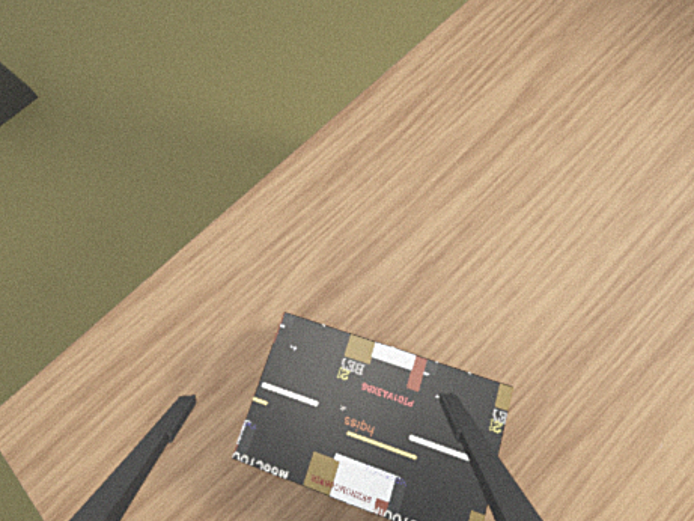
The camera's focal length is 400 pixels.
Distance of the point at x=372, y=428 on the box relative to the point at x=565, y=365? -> about 0.173 metres
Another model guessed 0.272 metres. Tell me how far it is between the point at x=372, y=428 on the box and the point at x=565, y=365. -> about 0.173 metres
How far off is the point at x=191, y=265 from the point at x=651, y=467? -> about 0.396 metres
